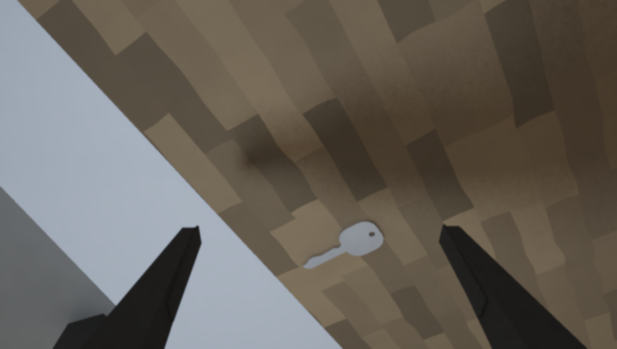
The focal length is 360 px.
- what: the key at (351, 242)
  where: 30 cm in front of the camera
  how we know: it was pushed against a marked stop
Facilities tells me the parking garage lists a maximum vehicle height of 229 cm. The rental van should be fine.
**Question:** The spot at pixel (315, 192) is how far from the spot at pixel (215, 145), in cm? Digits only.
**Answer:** 8.2

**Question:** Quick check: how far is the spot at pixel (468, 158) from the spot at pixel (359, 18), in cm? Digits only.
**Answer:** 13

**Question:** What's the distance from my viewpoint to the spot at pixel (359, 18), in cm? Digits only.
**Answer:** 21.5

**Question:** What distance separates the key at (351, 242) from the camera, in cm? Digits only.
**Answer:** 30

